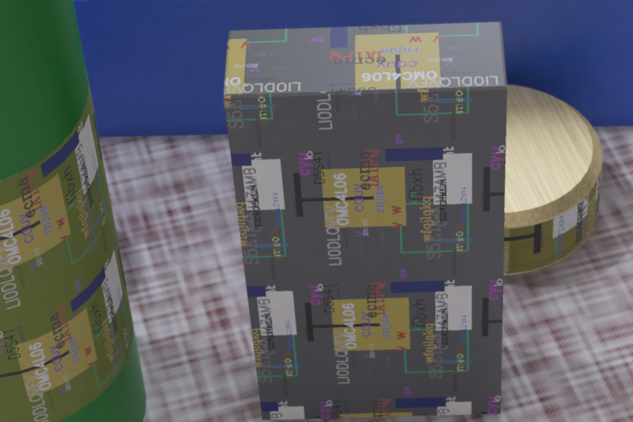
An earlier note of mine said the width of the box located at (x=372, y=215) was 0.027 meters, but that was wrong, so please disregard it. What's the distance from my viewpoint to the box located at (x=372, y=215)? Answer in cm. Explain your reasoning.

Actual size: about 8.9 cm
Endpoints: (239, 224), (504, 217)
Size in the image = sqrt((504 - 239)^2 + (224 - 217)^2) = 265 px
Focal length: about 1890 px
Depth = focal length * actual size / size in the image = 1890 * 8.9 / 265 = 63.5 cm
